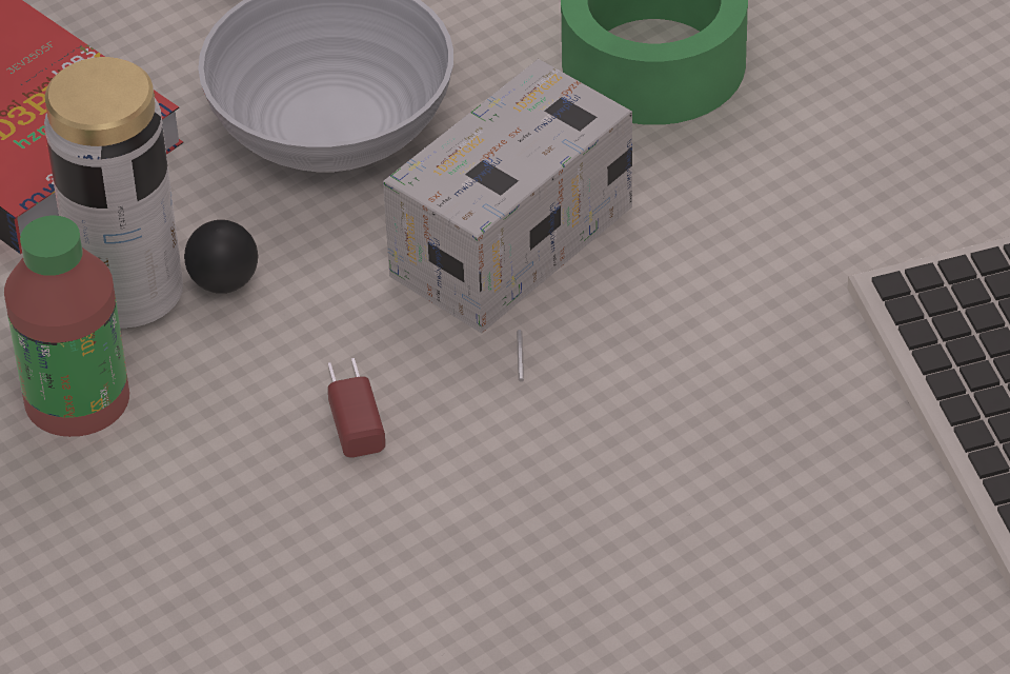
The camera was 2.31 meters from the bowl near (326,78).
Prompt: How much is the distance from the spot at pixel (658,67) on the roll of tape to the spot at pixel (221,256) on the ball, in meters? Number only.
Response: 0.31

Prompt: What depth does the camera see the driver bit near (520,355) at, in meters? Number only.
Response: 2.14

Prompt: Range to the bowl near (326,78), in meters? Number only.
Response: 2.31

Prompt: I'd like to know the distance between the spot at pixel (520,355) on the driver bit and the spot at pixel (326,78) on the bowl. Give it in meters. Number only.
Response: 0.28

